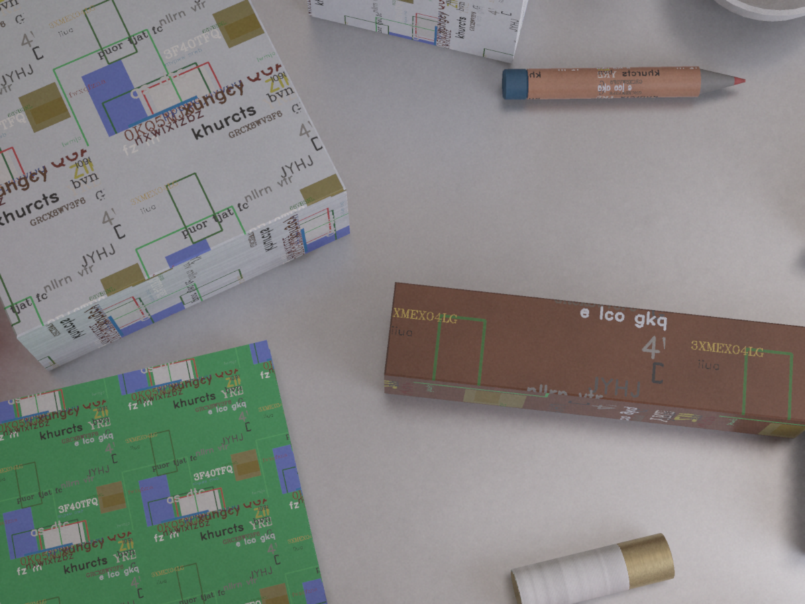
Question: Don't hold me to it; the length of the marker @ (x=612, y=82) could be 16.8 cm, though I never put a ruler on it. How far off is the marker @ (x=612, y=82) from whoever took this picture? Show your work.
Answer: Actual size ~ 12.1 cm
Edge pixels: (502, 84), (745, 80)
Apparent size = sqrt((745 - 502)**2 + (84 - 80)**2) = 243 px
Focal length ~ 1480 px
Distance = focal length * actual size / apparent size = 1480 * 12.1 / 243 = 73.7 cm
